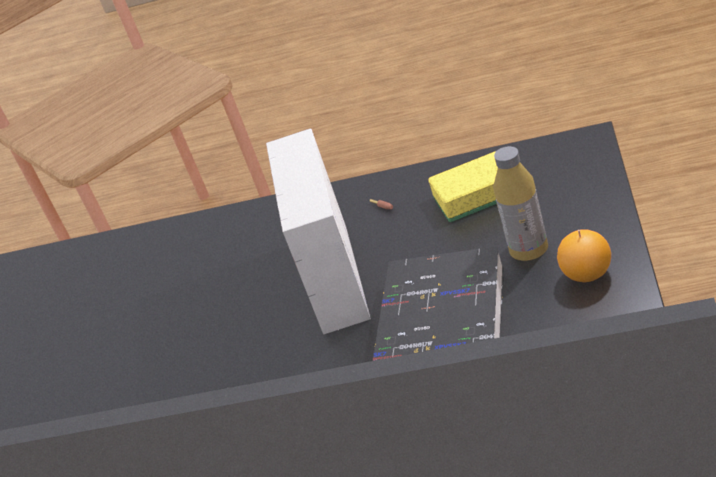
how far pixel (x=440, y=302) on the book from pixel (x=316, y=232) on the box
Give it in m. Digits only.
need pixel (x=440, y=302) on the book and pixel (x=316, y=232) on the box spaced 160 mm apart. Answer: 0.17
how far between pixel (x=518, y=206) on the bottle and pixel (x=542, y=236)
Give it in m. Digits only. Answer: 0.07
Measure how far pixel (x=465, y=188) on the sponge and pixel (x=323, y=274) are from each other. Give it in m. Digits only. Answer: 0.27
